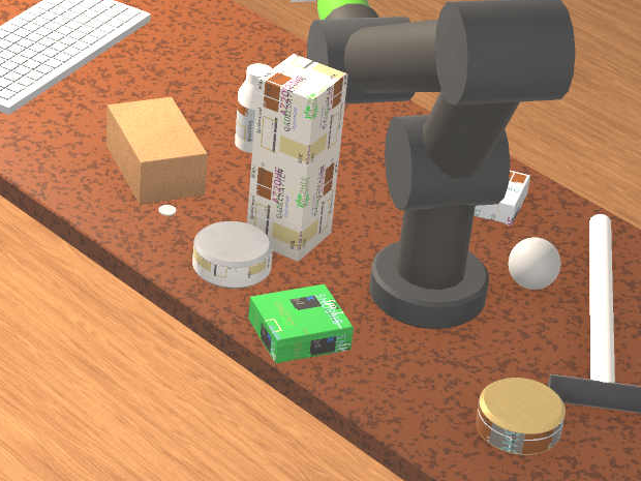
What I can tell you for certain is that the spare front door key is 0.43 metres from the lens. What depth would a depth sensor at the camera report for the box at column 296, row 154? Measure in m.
2.09
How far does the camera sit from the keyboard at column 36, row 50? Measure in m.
2.46
